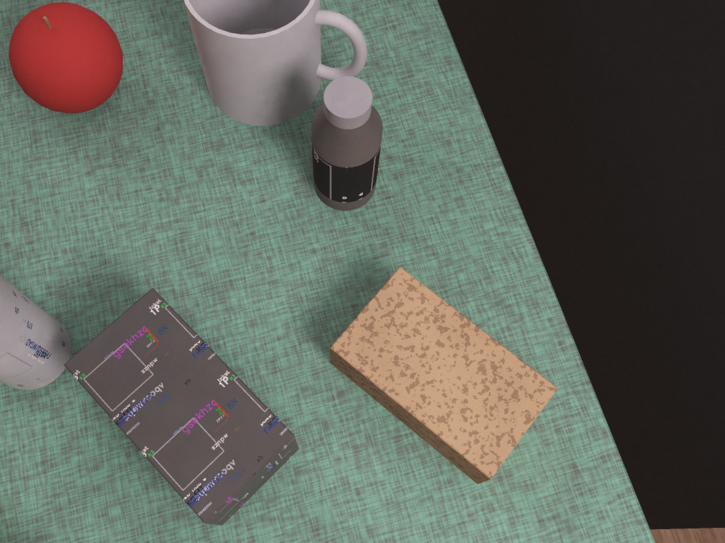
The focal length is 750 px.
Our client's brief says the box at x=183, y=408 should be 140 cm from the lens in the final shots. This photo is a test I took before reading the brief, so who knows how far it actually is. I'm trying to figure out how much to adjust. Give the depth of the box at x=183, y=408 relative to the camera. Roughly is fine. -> roughly 44 cm
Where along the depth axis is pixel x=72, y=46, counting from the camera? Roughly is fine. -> roughly 52 cm
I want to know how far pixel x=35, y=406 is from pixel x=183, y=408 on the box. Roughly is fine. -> roughly 14 cm
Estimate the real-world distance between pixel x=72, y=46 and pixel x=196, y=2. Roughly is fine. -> roughly 9 cm
